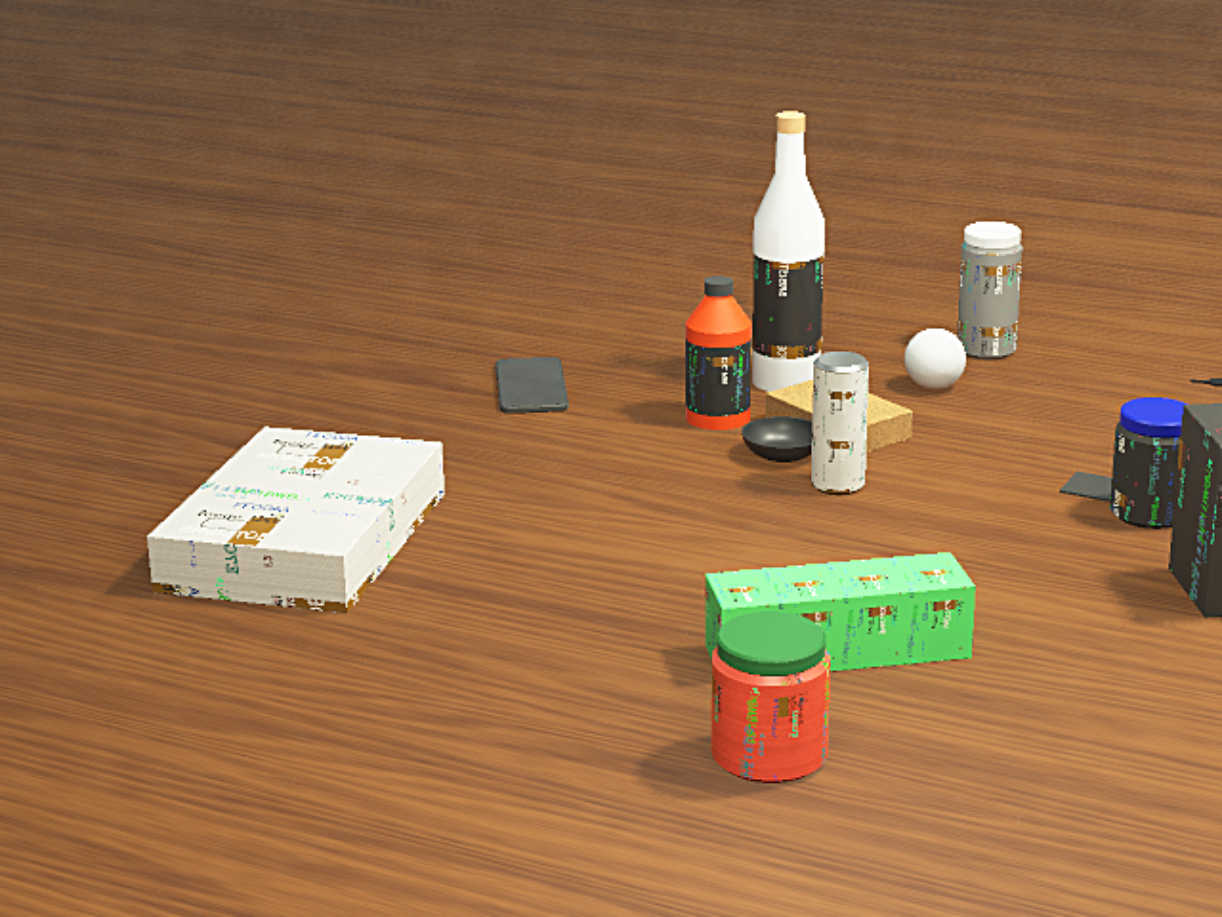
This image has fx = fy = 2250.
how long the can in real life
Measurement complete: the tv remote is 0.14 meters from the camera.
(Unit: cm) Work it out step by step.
Depth ≈ 219.0 cm
Edges: (837, 494), (841, 352)
Size in the image = √((841 - 837)² + (494 - 352)²) = 142 px
Actual size = depth × size in the image / focal length = 219.0 × 142 / 2250 = 13.8 cm
